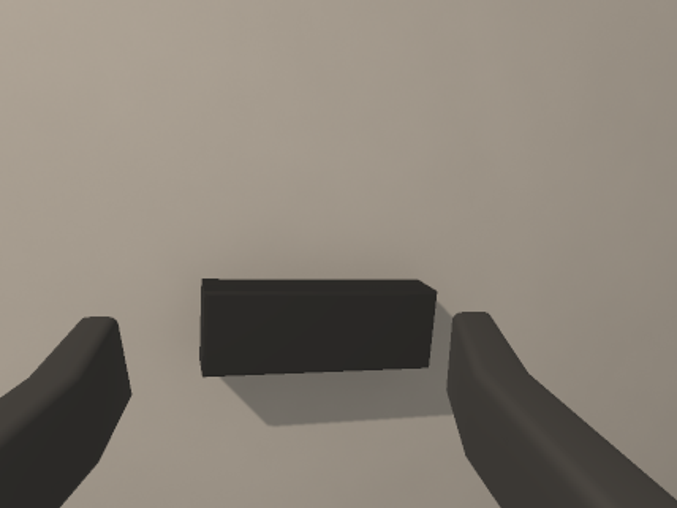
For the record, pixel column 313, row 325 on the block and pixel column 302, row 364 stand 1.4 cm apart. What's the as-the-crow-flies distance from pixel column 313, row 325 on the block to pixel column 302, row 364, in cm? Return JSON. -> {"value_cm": 1.4}
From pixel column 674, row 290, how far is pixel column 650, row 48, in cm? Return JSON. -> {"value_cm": 10.1}
